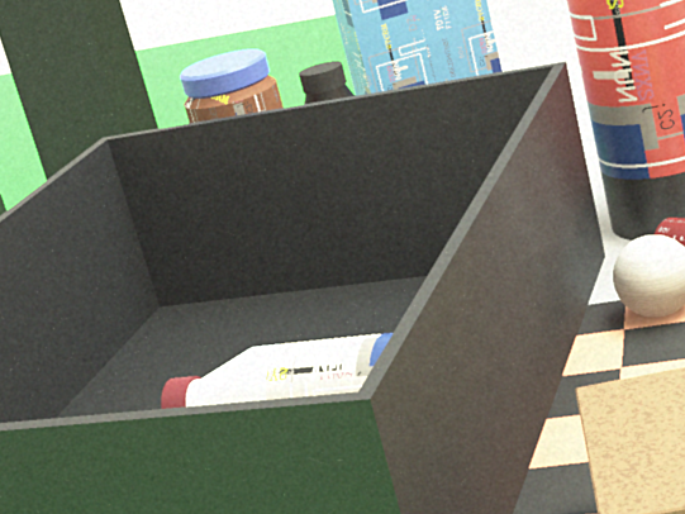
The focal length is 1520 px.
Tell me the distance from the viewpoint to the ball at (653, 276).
About 77.5 centimetres
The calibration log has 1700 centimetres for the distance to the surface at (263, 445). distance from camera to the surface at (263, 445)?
It looks closer to 52.8 centimetres, so I'd double-check that 1700 centimetres.
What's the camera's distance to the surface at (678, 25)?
About 85.3 centimetres
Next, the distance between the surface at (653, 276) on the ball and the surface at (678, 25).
About 16.2 centimetres
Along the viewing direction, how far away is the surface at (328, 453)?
About 52.1 centimetres
